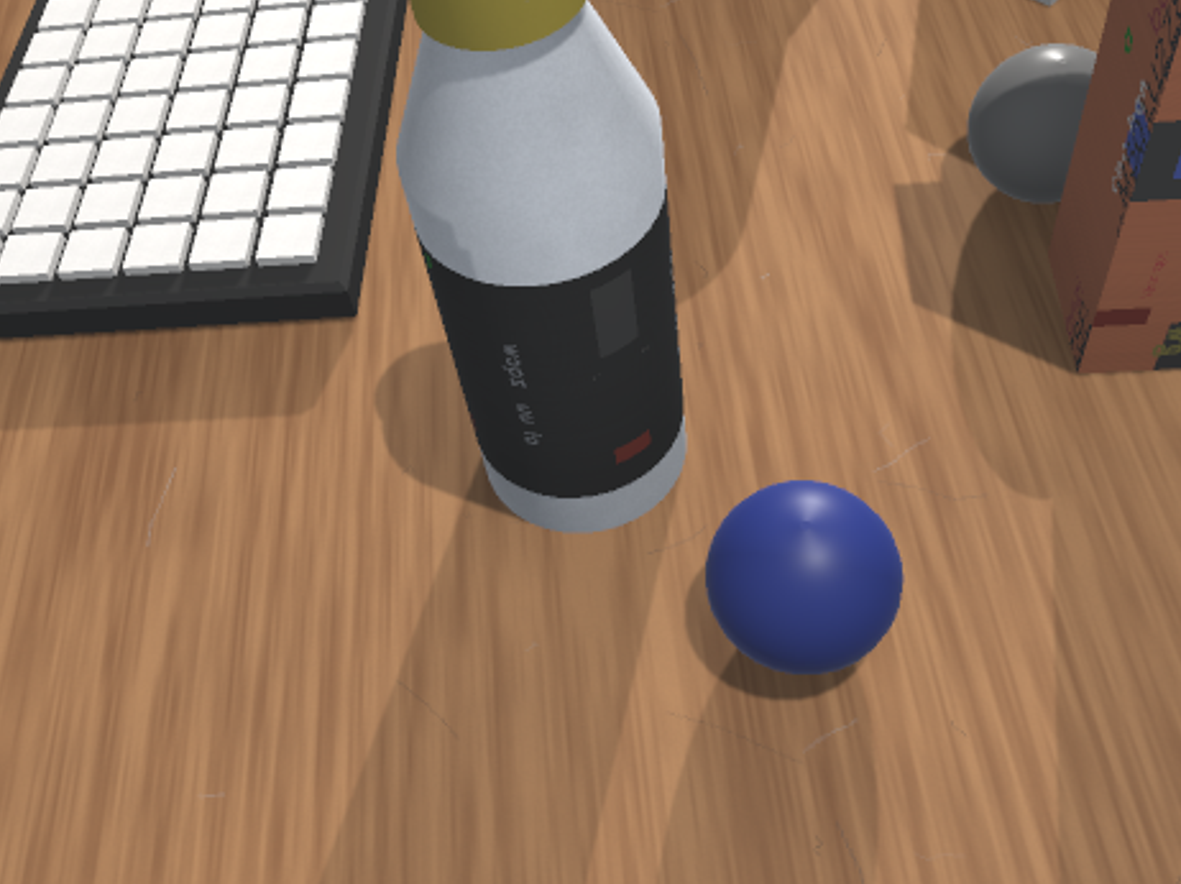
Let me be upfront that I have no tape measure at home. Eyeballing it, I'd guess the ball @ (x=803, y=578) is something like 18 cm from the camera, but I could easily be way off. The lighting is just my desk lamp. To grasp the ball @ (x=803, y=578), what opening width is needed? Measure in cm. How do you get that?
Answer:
Depth ≈ 26.0 cm
Edge pixels: (706, 577), (901, 577)
Size in pixels = 901 − 706 = 195 px
Focal length ≈ 1310 px
Actual size = depth × size in pixels ÷ focal length = 26.0 × 195 ÷ 1310 = 3.9 cm
